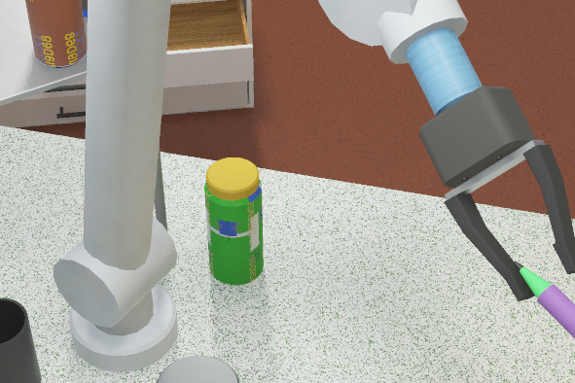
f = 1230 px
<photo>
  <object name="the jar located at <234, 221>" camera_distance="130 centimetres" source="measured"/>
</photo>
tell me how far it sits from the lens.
That's 130 centimetres.
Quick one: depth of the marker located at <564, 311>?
89.9 centimetres.
